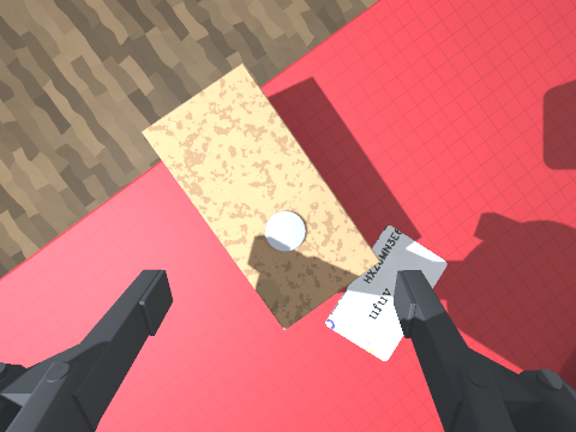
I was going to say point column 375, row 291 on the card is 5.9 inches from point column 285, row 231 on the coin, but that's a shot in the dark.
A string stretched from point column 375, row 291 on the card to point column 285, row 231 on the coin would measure 4.1 inches.
